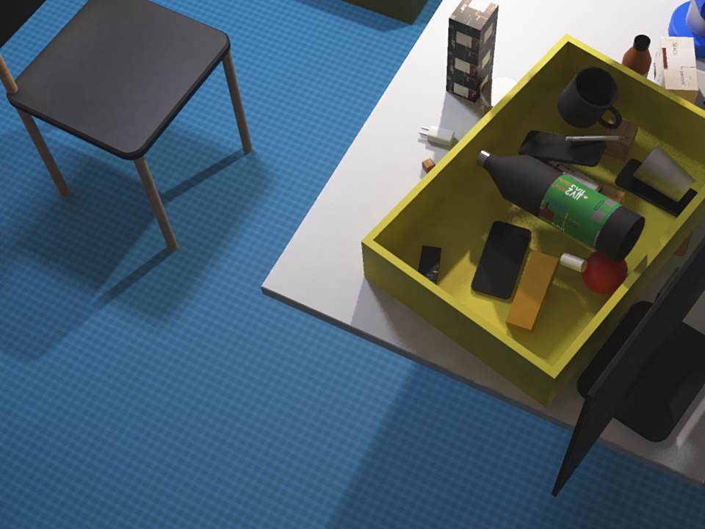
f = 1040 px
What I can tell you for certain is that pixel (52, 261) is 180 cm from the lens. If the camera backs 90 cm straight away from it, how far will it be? 270 cm
